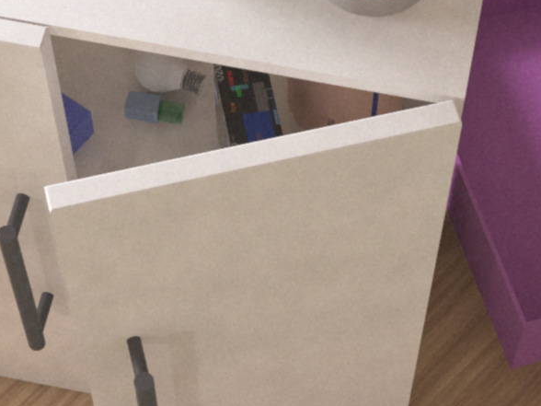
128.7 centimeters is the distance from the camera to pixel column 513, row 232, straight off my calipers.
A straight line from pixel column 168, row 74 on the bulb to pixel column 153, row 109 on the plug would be 2.4 centimeters long.
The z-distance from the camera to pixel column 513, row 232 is 128.7 centimeters.
